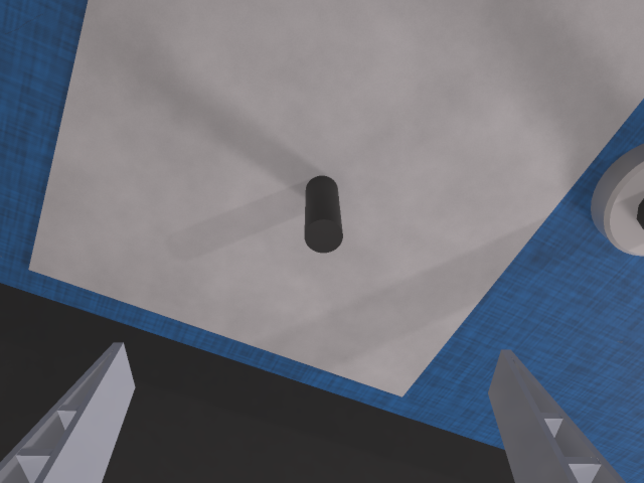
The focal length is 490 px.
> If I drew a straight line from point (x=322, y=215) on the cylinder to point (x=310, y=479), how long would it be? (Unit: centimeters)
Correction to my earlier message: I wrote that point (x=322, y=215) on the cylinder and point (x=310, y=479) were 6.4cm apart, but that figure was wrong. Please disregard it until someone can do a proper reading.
60.5
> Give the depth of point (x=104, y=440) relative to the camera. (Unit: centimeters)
12.1
